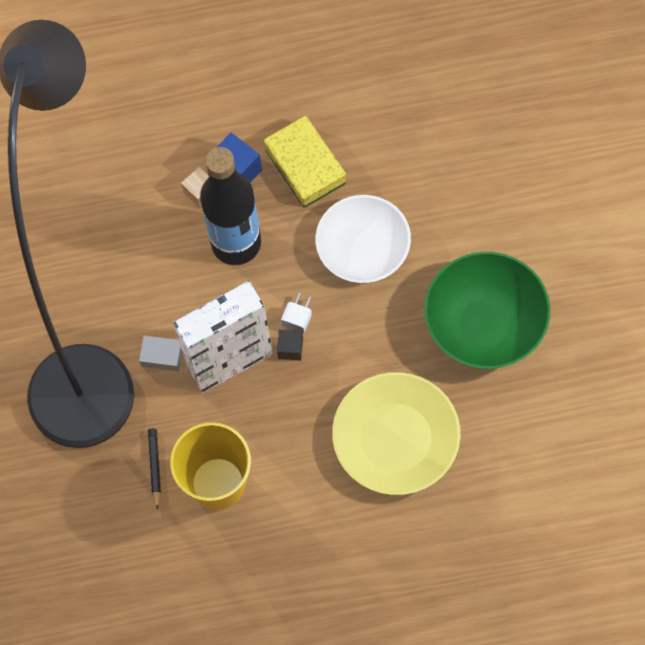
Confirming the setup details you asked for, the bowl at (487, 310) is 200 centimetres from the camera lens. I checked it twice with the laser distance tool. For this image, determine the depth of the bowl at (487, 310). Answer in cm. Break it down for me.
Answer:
Depth = 200.0 cm (as stated)
So the depth is 200.0 cm.
